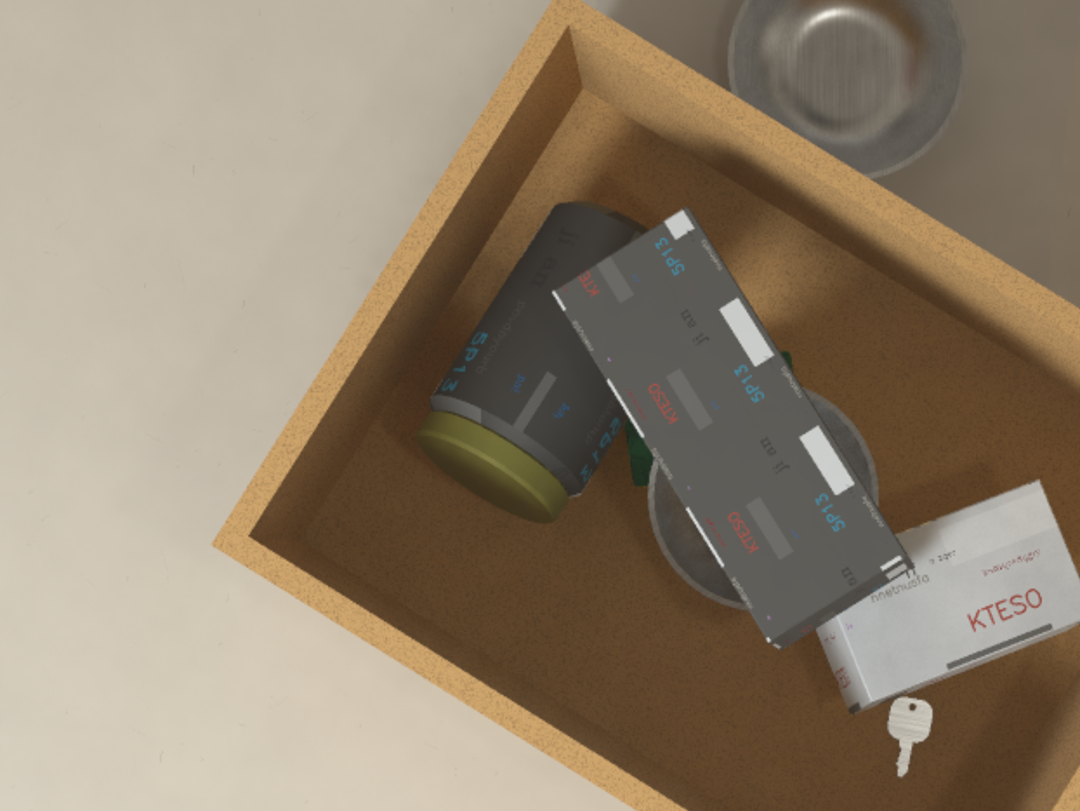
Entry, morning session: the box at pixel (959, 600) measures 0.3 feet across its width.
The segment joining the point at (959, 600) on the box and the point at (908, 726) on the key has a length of 0.6 feet.
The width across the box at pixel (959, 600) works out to 0.3 feet.
